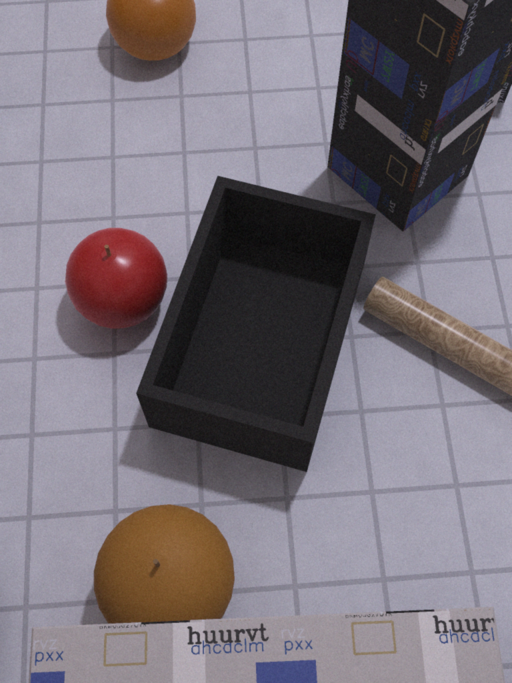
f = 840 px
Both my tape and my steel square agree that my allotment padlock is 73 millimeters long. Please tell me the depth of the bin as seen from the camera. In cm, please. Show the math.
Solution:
Actual size ≈ 16.4 cm
Opposite edges: (217, 446), (287, 192)
Size in the image = sqrt((287 - 217)^2 + (446 - 192)^2) = 263 px
Depth = focal length * actual size / size in the image = 840 * 16.4 / 263 = 52.4 cm
